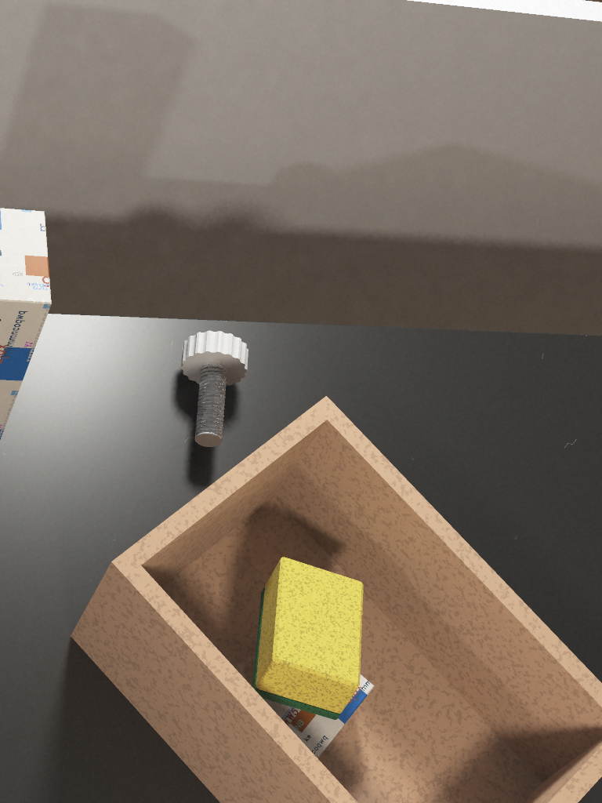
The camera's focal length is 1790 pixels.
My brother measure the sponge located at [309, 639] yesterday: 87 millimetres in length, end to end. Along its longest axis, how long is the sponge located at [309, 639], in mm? 87 millimetres
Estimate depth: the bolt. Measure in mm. 1158 millimetres
